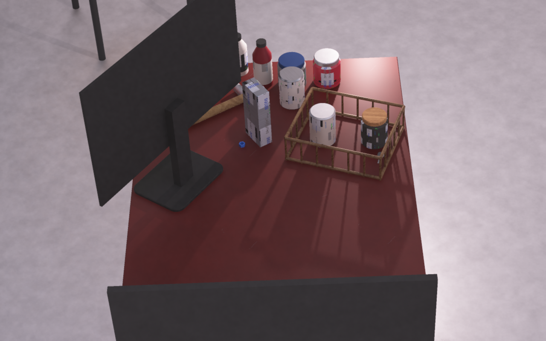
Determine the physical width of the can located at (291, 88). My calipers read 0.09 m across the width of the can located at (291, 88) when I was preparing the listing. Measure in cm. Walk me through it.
True size ≈ 9.0 cm (your figure)
So the width is 9.0 cm.
